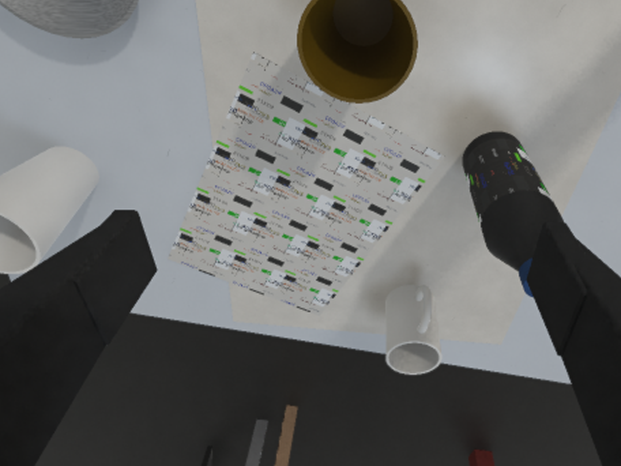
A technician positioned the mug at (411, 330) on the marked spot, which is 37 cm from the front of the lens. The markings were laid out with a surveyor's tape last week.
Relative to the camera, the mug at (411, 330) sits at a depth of 37 cm.
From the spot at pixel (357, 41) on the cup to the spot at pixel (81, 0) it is 17.5 cm.
